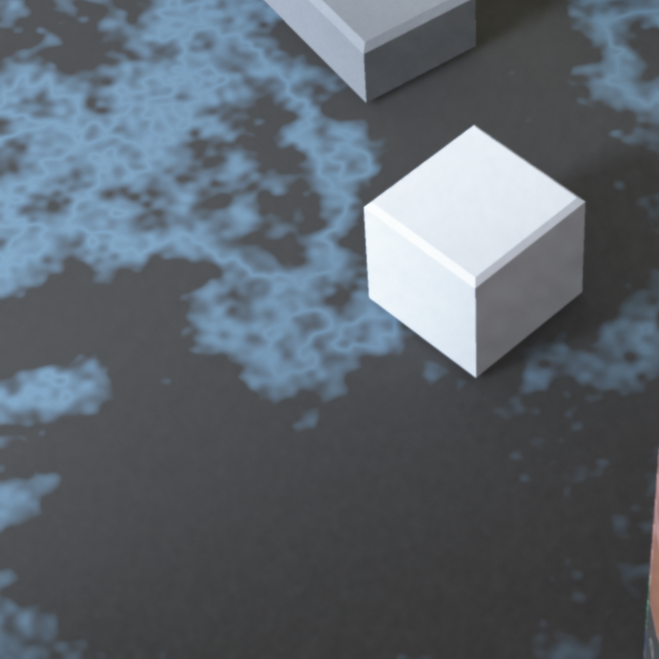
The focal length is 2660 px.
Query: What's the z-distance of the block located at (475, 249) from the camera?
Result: 19.2 inches.
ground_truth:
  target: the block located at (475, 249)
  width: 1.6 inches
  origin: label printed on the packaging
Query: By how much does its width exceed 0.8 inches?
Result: 0.8 inches.
